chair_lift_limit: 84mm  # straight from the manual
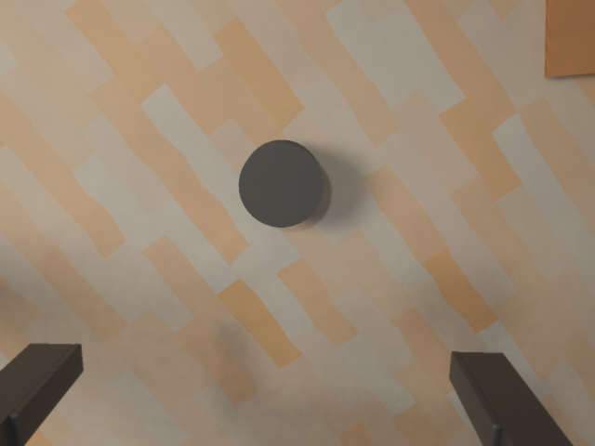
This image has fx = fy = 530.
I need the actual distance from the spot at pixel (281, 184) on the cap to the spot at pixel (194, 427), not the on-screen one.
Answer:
178mm
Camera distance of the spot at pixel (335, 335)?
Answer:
336mm
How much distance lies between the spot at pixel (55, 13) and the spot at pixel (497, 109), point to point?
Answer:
253mm
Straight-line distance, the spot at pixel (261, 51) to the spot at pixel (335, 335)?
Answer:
177mm
